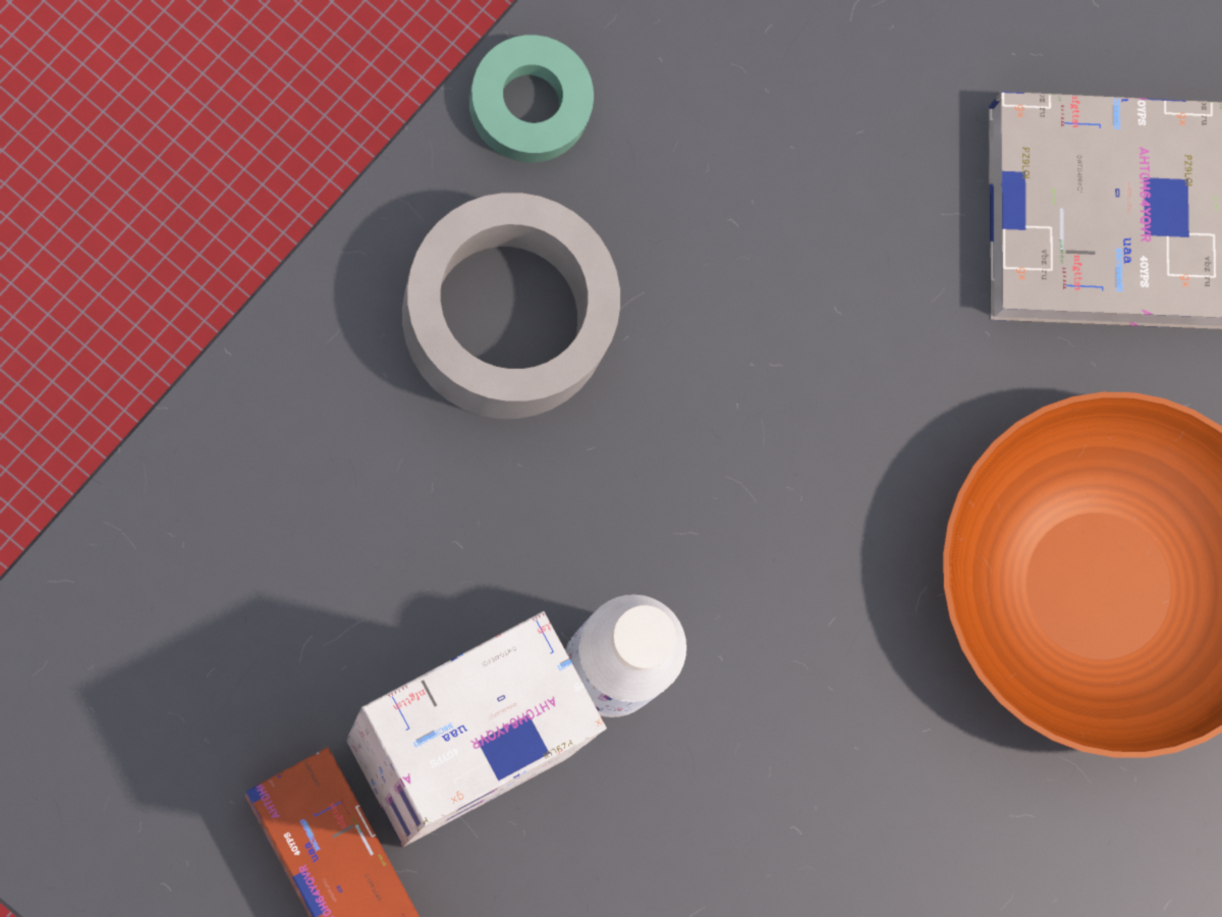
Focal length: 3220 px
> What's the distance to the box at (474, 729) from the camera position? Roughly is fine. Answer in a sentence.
The camera sees the box at (474, 729) at a depth of 1.5 m.
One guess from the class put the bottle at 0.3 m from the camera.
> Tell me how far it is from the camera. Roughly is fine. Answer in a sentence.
Along the camera's viewing axis, the bottle is 1.5 m out.
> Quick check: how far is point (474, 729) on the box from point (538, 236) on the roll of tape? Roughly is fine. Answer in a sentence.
The 3D distance between point (474, 729) on the box and point (538, 236) on the roll of tape comes to 0.3 m.
